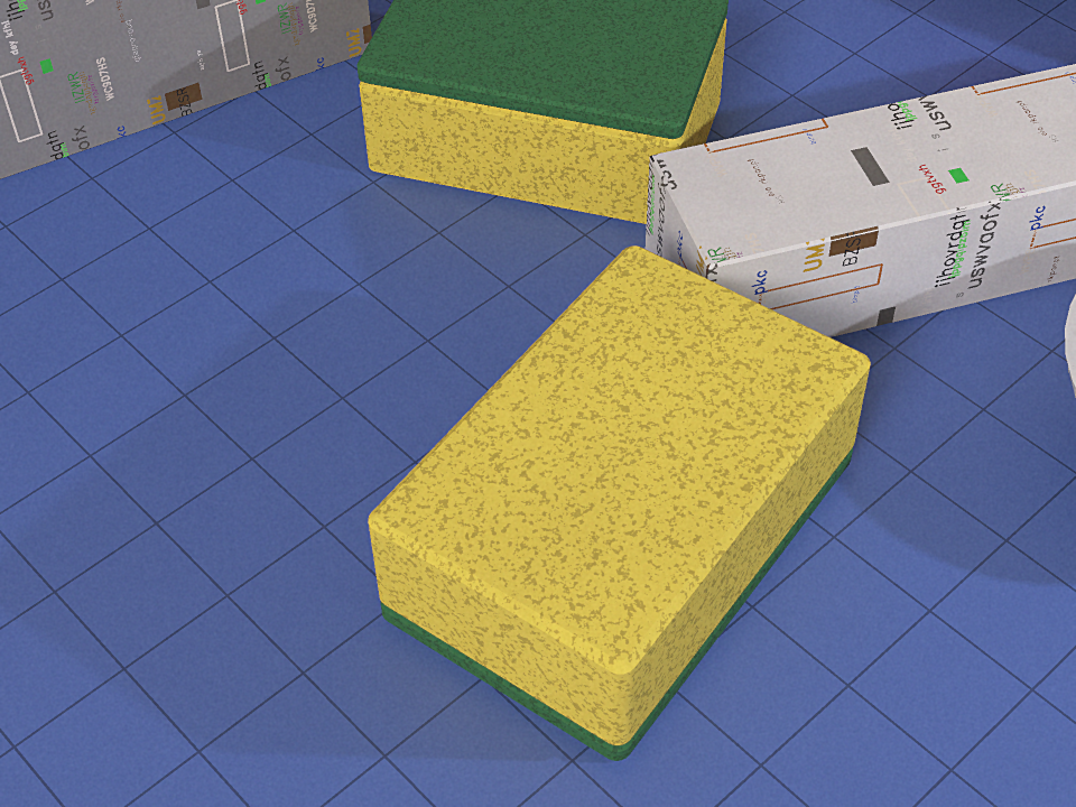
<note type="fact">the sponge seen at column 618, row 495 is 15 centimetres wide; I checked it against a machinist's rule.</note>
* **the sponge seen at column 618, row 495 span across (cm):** 15
